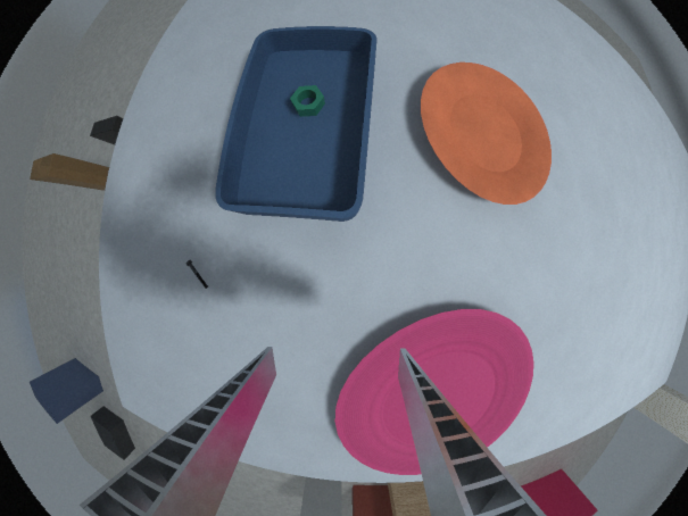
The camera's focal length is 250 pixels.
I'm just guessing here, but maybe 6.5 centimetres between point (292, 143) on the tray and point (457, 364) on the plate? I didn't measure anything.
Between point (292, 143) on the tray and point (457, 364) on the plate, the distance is 25.7 centimetres.
